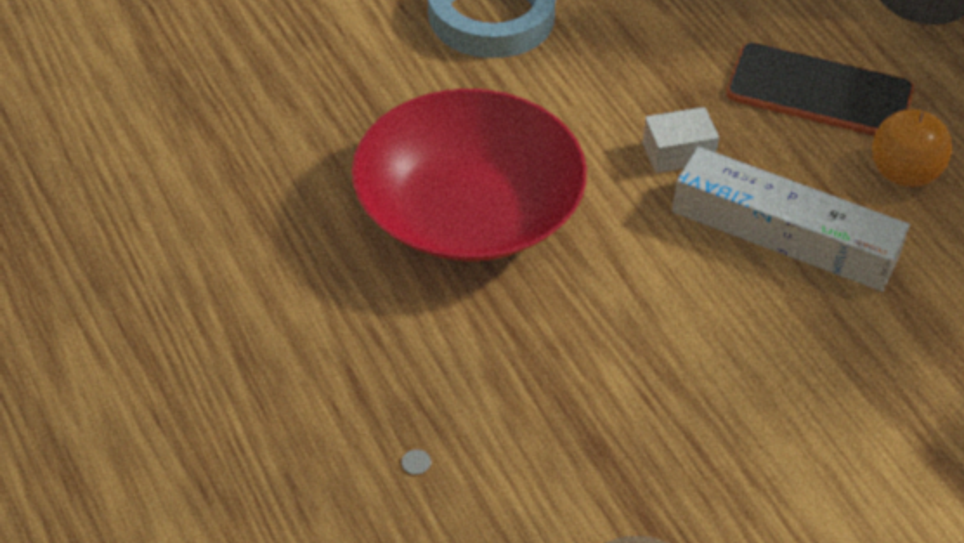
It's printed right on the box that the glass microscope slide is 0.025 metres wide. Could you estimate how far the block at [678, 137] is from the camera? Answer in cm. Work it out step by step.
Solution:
True span ~ 5.6 cm
Edges: (646, 145), (716, 134)
Span in the image = sqrt((716 - 646)**2 + (145 - 134)**2) = 71 px
Focal length ~ 1620 px
Distance from the camera = focal length * true span / span in the image = 1620 * 5.6 / 71 = 127.8 cm
